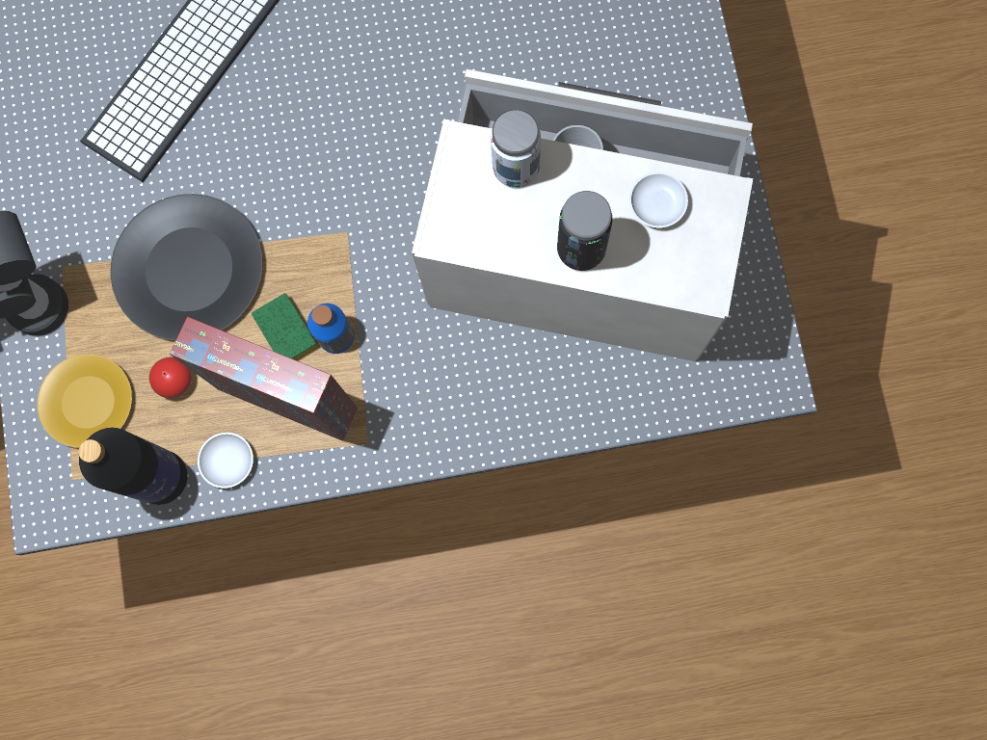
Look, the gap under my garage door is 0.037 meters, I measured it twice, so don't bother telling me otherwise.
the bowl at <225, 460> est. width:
0.09 meters.
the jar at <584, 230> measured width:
0.07 meters.
